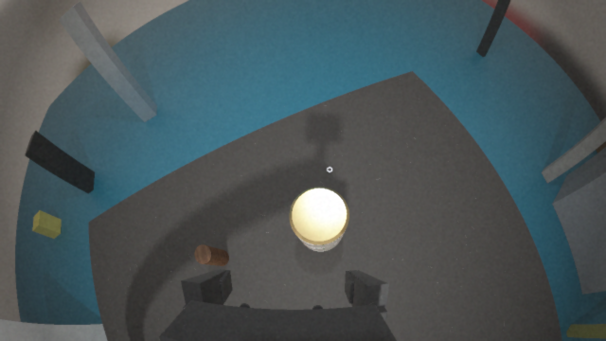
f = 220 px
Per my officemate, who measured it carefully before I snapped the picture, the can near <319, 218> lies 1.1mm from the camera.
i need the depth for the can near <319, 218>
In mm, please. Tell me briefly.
1.1mm can't be right. It looks like about 262mm.
